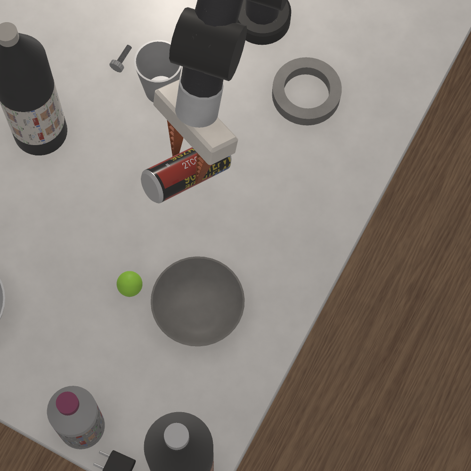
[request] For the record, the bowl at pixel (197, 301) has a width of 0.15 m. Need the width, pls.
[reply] 0.15 m
